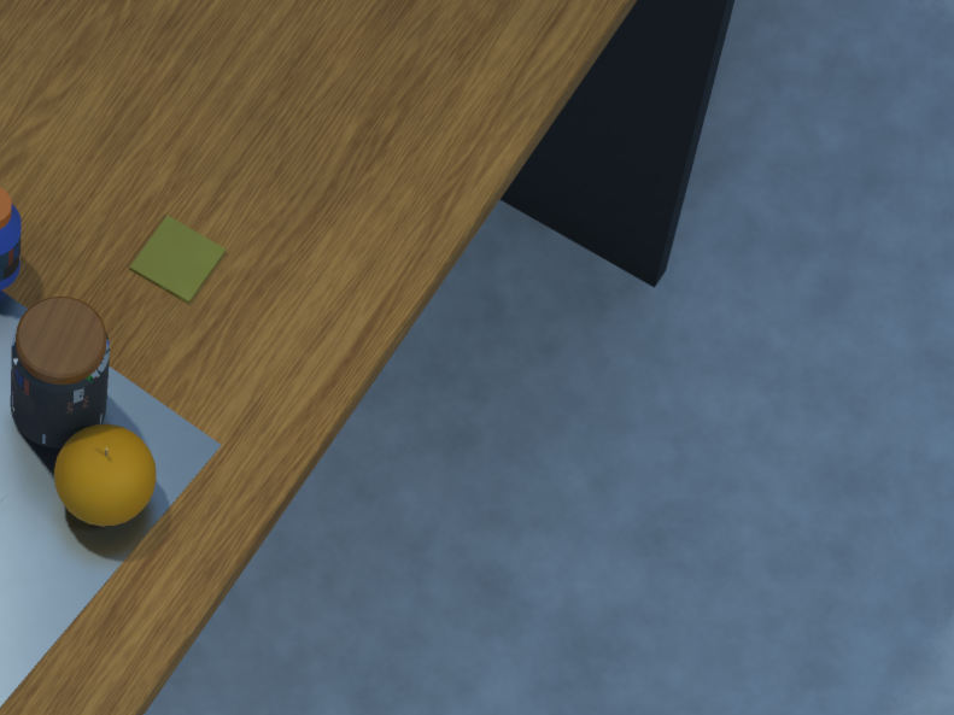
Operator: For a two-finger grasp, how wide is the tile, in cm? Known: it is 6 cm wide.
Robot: 6 cm wide.
